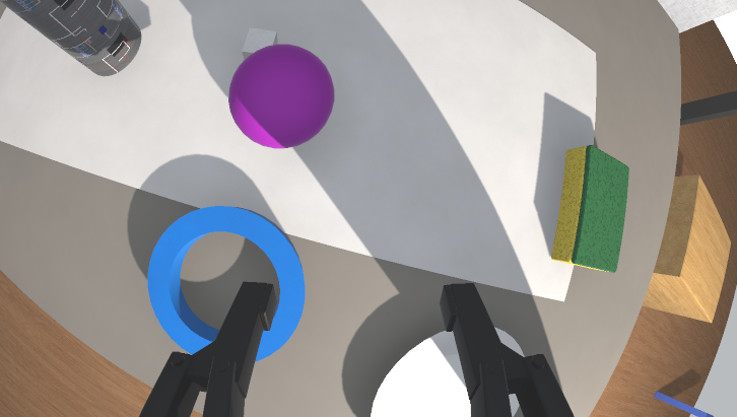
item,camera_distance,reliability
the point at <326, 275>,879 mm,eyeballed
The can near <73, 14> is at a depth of 116 mm.
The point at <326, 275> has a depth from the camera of 237 mm.
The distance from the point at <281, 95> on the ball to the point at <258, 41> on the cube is 76 mm.
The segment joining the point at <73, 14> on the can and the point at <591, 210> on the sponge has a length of 407 mm.
